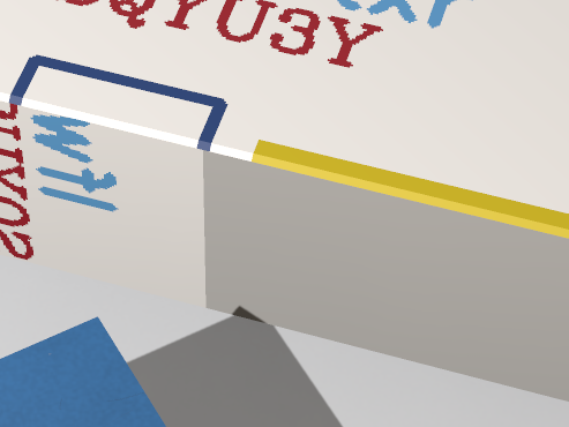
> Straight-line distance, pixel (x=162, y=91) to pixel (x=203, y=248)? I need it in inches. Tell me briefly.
About 1 inch, straight-line.
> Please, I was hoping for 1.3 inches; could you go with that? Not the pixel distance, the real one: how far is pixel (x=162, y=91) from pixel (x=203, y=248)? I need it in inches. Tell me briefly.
Estimated: 1 inch.
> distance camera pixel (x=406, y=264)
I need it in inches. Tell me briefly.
Looks like 12.2 inches.
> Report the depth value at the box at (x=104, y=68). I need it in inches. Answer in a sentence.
The depth is 12.2 inches.
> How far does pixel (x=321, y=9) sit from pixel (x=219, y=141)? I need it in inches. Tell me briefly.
roughly 1.1 inches
